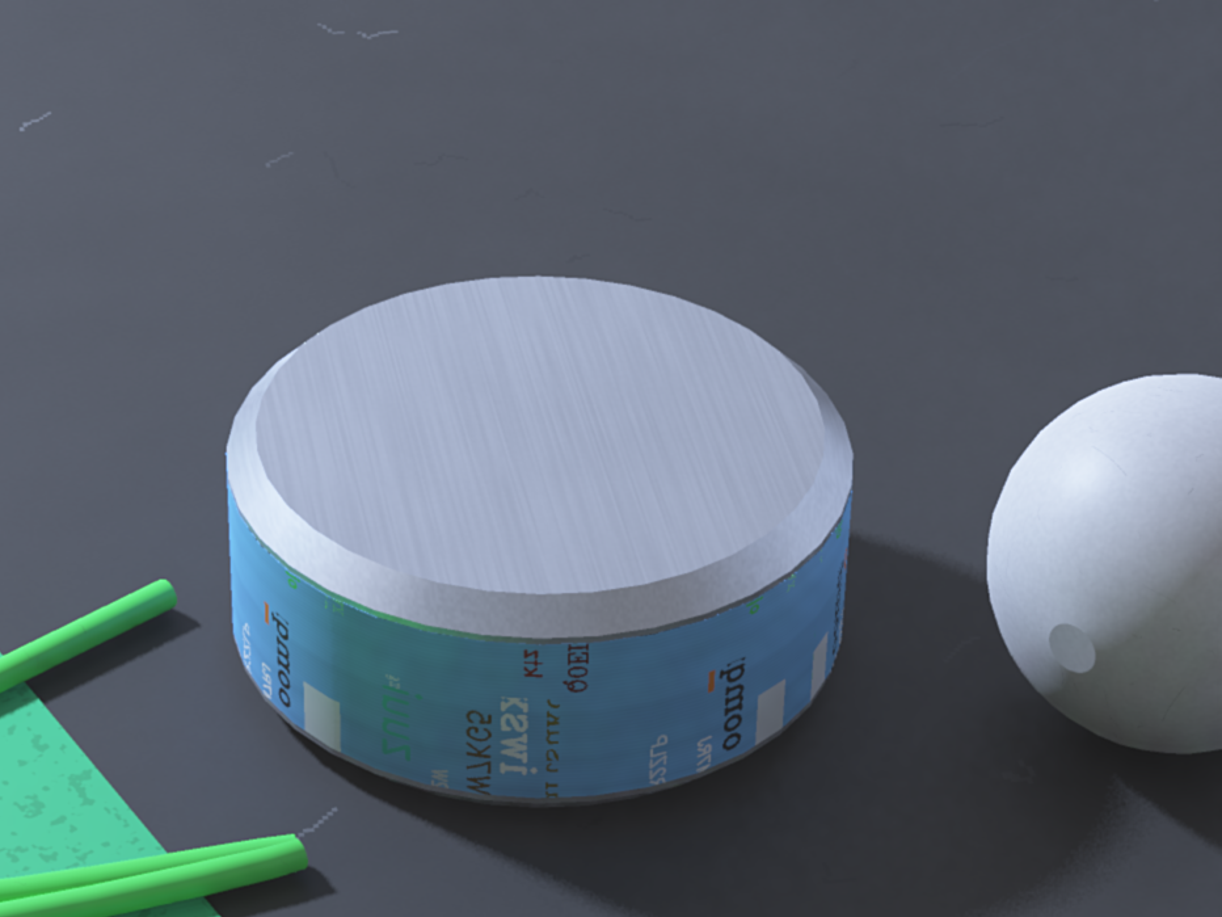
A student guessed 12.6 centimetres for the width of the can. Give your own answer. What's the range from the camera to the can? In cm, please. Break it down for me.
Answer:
Actual size ≈ 8.2 cm
Endpoints: (230, 542), (847, 542)
Size in the image = 847 - 230 = 617 px
Focal length ≈ 3850 px
Distance = focal length * actual size / size in the image = 3850 * 8.2 / 617 = 51.2 cm
